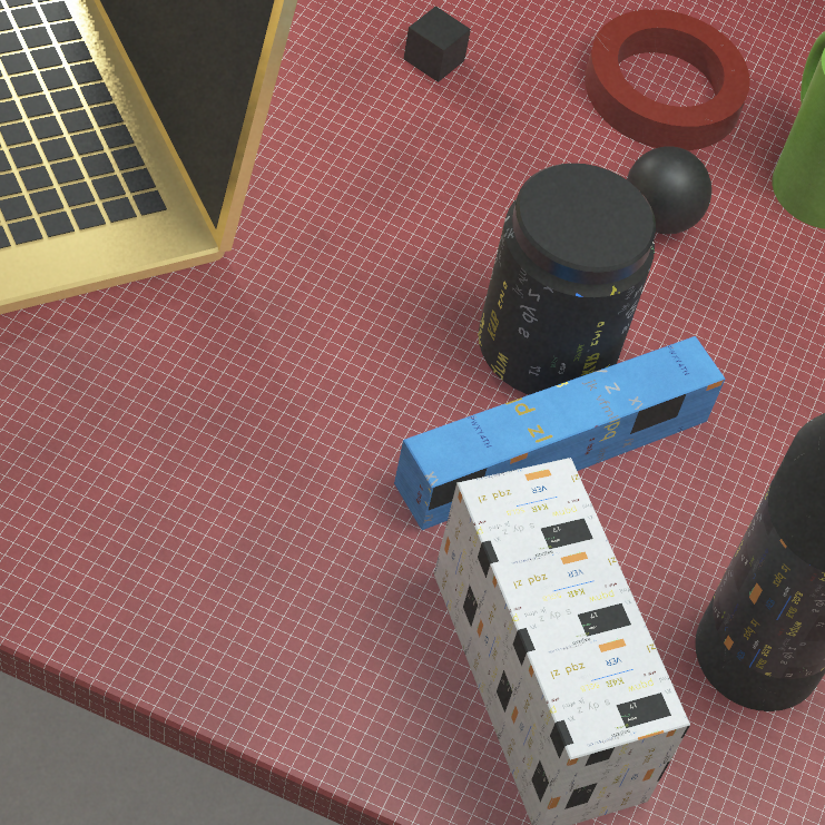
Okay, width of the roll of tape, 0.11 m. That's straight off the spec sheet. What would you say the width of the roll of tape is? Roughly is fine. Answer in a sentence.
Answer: In reality, the roll of tape is 0.11 m wide.
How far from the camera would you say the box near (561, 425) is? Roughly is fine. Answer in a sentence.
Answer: The depth of the box near (561, 425) is 1.05 m.
